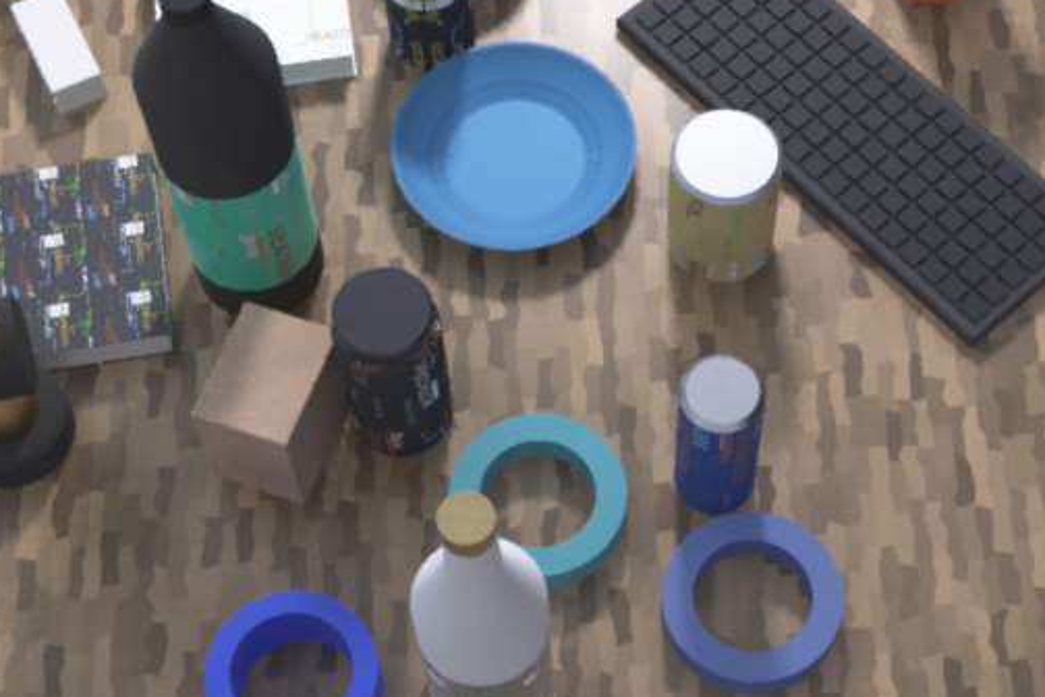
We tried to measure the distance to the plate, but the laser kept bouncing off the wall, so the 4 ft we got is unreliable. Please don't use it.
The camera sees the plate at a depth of 5 ft.
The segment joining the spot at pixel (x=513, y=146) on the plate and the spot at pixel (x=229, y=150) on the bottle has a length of 1 ft.
